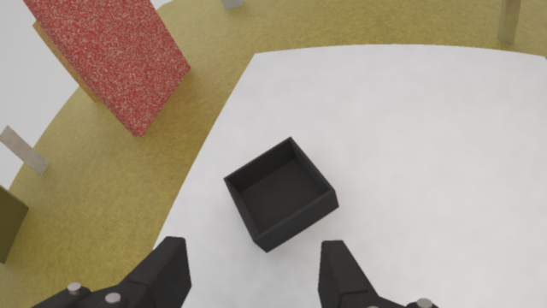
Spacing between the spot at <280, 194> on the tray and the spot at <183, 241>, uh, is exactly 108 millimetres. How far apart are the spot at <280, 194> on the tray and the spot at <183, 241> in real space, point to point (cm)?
10.8 centimeters, as you mentioned.

